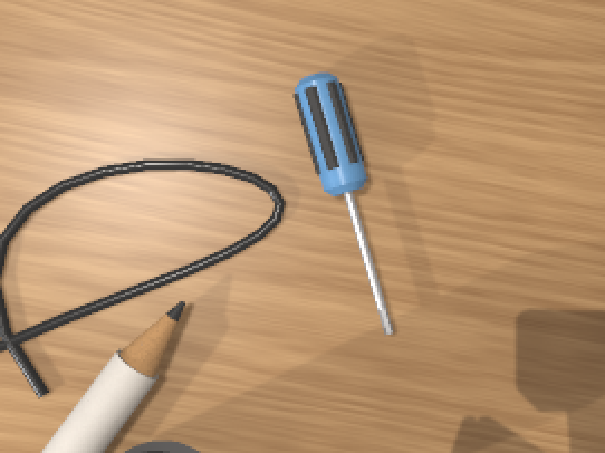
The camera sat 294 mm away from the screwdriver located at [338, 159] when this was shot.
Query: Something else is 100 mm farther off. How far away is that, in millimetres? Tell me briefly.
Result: That would be 394 mm.
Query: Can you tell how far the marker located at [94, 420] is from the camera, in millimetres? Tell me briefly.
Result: The camera sees the marker located at [94, 420] at a depth of 293 mm.
